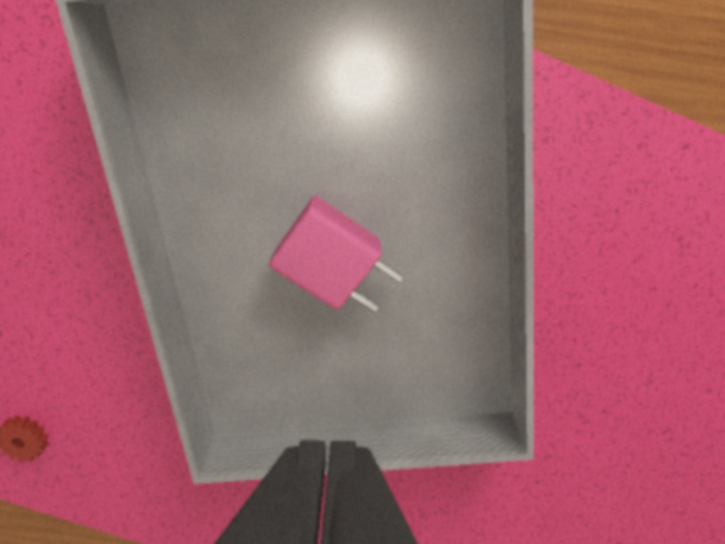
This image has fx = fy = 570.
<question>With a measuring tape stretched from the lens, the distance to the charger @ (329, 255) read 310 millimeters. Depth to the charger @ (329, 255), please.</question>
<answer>310 millimeters</answer>
